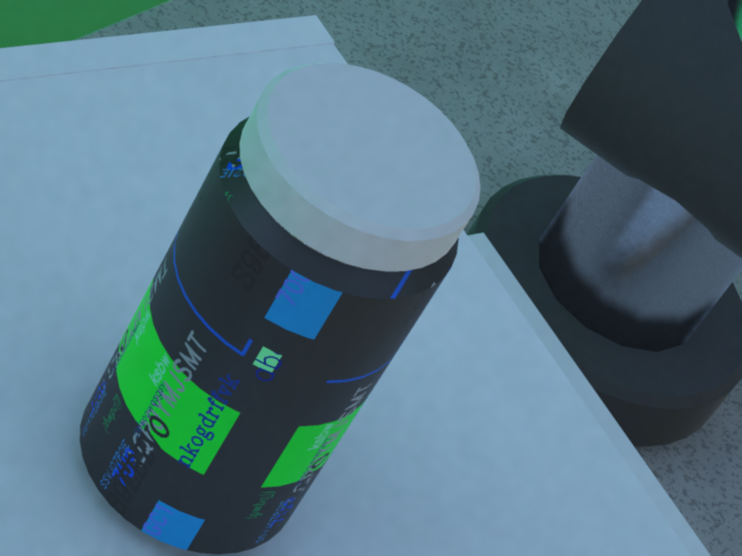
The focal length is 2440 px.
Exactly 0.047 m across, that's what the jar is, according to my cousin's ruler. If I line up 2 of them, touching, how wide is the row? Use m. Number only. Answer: 0.094
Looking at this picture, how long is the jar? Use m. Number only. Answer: 0.105
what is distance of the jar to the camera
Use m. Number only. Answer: 0.442
